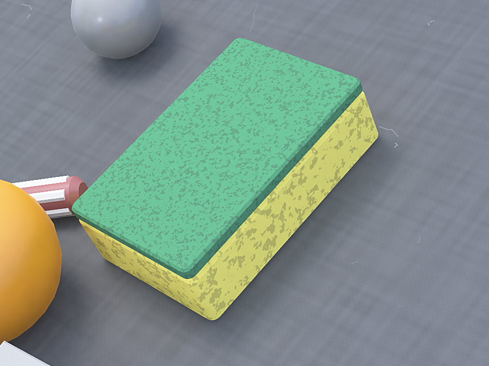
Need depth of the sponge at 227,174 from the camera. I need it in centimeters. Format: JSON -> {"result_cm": 43.2}
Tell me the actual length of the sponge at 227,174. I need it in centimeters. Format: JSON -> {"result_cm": 11}
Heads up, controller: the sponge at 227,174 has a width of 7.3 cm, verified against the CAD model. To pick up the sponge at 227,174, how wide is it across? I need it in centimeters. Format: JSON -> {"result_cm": 7.3}
